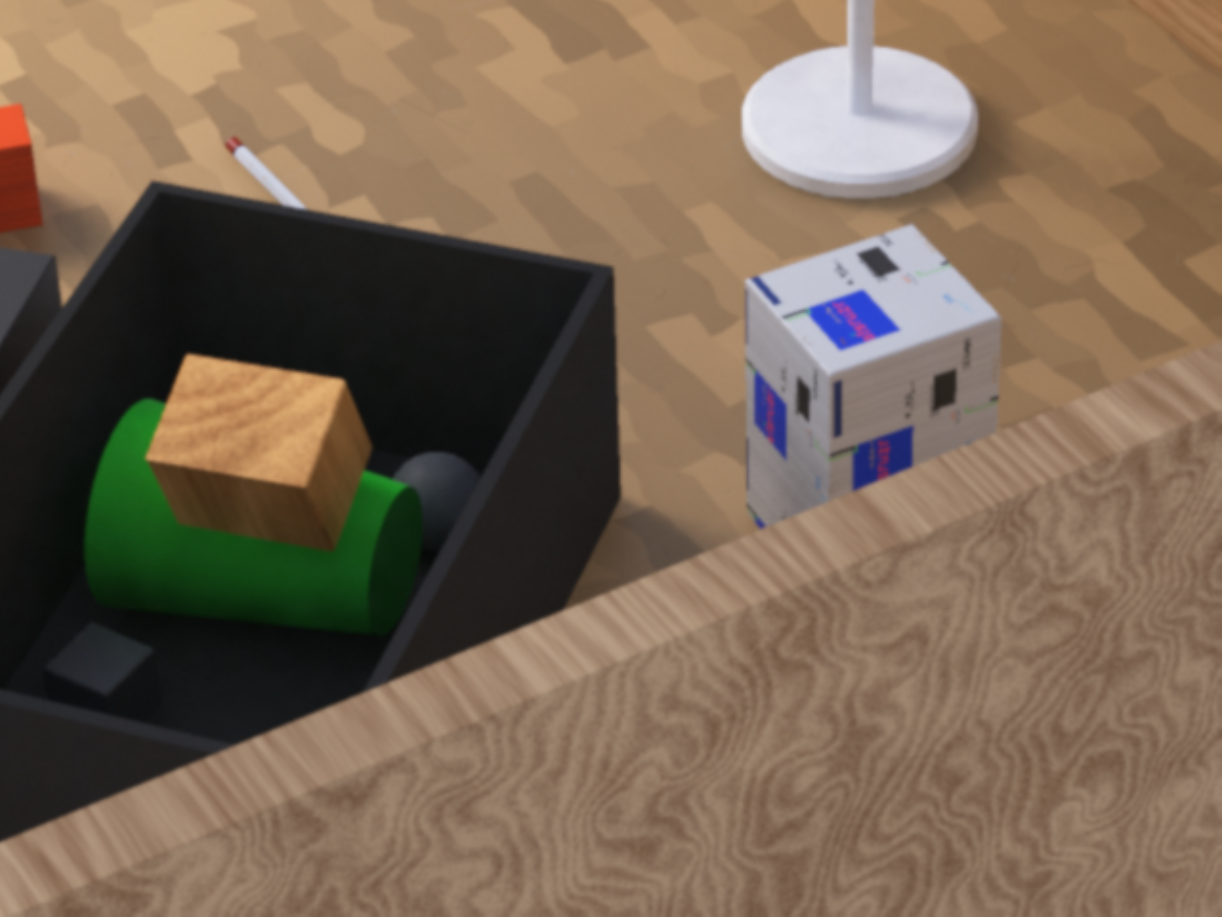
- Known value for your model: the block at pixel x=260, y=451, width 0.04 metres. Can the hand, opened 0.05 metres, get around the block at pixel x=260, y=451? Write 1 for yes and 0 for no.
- 1
